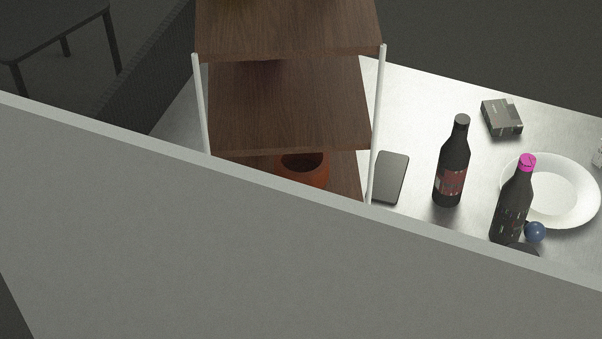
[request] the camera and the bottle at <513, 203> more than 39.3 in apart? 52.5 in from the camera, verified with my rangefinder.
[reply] Yep.
